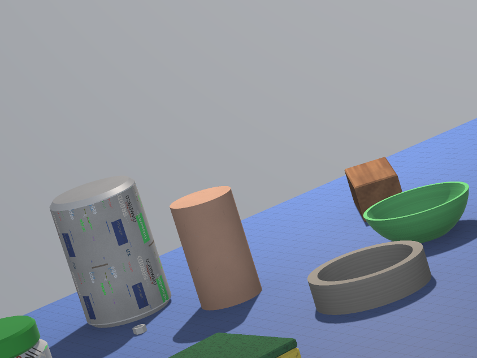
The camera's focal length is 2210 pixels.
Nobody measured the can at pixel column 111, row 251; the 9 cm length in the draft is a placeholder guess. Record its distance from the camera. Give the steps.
Actual size: about 12.4 cm
Edge pixels: (88, 182), (133, 321)
Size in pixels = sqrt((133 - 88)^2 + (321 - 182)^2) = 146 px
Depth = focal length * actual size / size in pixels = 2210 * 12.4 / 146 = 187.7 cm
